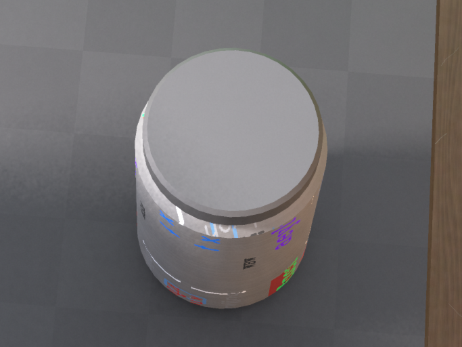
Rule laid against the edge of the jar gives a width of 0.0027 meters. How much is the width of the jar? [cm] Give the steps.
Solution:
0.0027 meters can't be right, so I'll go by the picture.
Distance ≈ 82.1 cm
Endpoints: (136, 180), (323, 175)
Size in pixels = √((323 − 136)² + (180 − 175)²) = 187 px
Focal length ≈ 1920 px
Physical size = distance × size in pixels ÷ focal length = 82.1 × 187 ÷ 1920 = 8.0 cm
